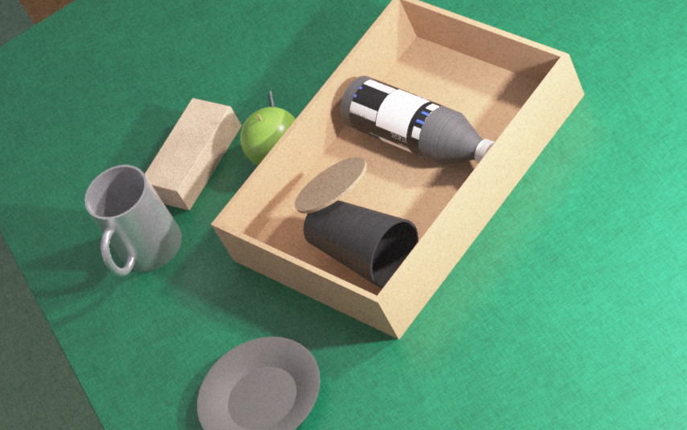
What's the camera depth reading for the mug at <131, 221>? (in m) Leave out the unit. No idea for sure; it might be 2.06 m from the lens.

2.62

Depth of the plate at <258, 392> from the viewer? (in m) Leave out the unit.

2.52

